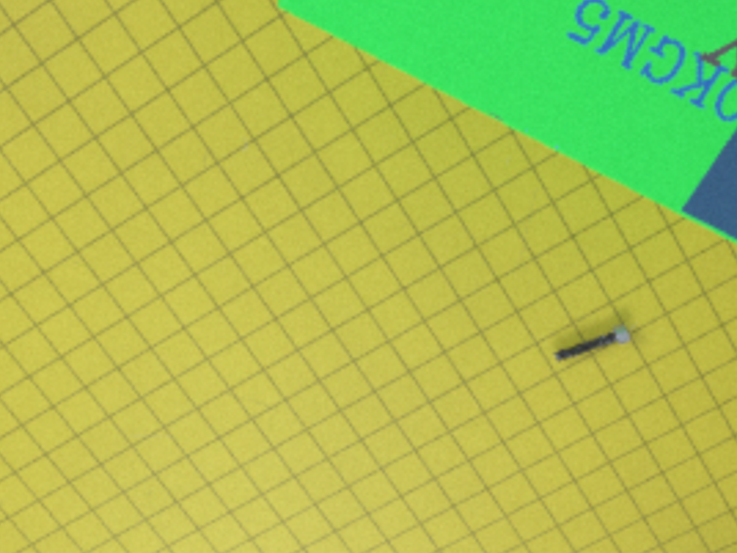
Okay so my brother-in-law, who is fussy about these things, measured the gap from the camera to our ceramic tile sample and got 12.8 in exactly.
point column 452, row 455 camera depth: 10.8 in.
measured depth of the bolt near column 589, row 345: 10.3 in.
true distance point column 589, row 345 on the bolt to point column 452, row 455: 1.8 in.
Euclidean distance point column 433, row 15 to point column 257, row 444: 5.1 in.
